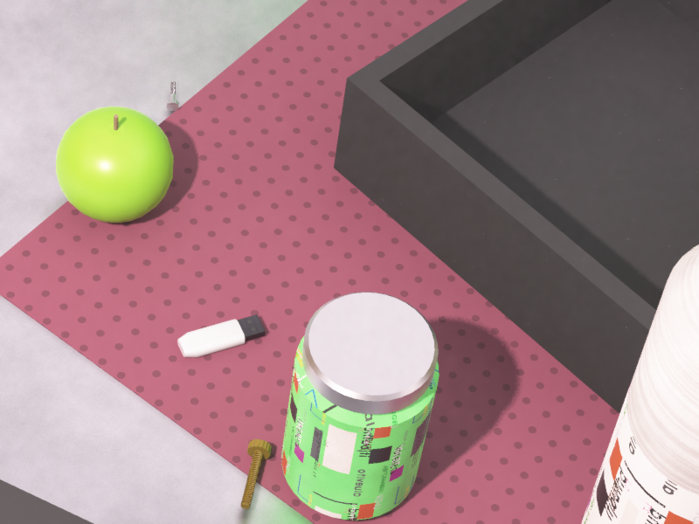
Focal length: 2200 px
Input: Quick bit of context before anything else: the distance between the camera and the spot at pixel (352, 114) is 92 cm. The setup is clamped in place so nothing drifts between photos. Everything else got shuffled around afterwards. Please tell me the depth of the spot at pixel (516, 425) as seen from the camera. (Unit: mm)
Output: approx. 879mm
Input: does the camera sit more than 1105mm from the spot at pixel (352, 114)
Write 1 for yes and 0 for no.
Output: 0
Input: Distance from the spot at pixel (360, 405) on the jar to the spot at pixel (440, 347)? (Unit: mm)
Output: approx. 123mm
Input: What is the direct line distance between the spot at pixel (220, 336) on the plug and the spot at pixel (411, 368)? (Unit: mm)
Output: approx. 121mm
